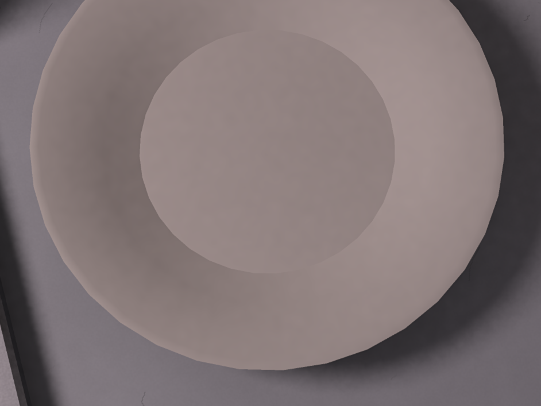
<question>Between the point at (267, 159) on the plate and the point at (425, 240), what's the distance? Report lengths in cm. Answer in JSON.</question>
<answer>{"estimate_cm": 6.3}</answer>
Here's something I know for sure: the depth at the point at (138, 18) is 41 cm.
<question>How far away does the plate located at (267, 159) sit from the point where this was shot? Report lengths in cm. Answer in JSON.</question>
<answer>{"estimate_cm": 40.7}</answer>
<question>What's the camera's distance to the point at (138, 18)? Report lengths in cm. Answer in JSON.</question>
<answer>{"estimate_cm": 41}</answer>
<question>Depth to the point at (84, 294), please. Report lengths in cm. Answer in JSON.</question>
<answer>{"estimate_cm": 39.9}</answer>
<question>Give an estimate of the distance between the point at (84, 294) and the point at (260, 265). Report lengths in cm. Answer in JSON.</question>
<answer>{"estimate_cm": 6.3}</answer>
